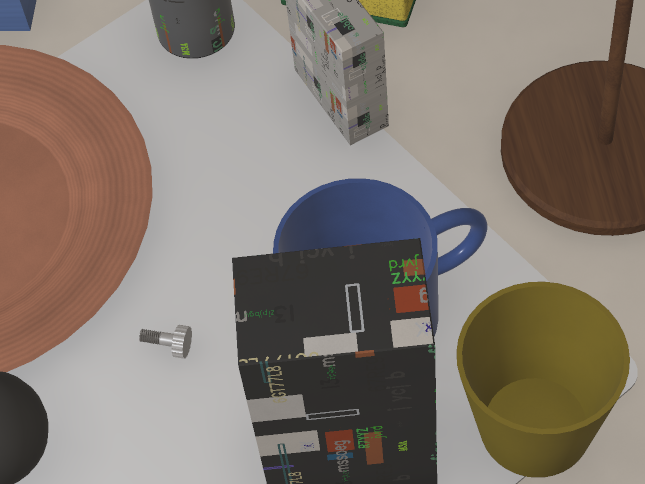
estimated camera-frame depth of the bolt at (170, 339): 92 cm
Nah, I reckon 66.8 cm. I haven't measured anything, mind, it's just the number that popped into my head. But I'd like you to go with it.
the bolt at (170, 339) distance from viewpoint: 92 cm
